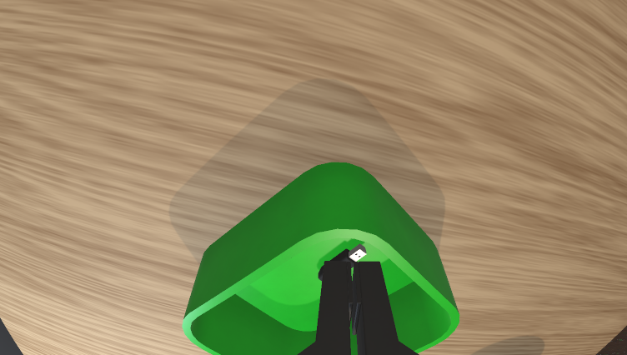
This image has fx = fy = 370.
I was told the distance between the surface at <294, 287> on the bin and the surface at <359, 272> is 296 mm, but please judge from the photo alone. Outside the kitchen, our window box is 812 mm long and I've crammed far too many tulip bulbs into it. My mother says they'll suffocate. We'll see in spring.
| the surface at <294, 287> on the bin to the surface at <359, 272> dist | 223 mm. |
